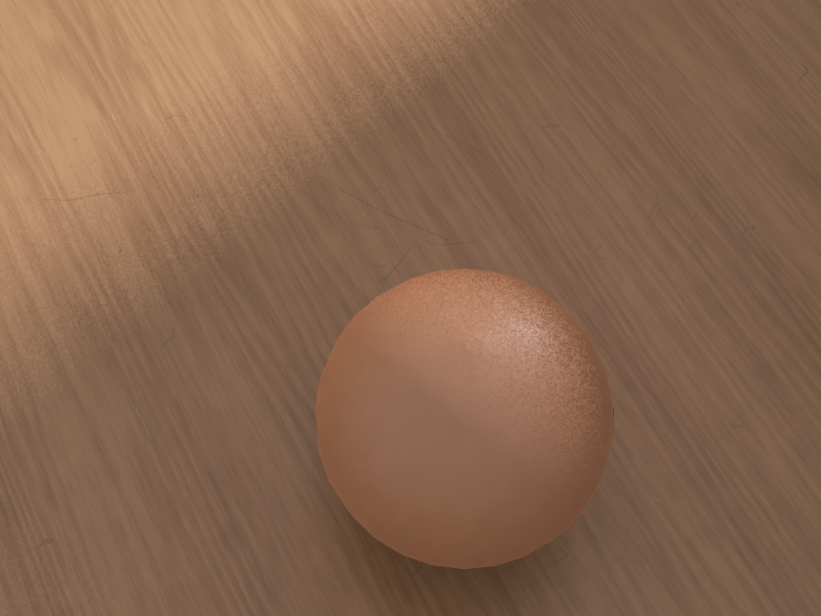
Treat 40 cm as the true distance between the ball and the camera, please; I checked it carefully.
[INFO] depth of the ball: 40 cm
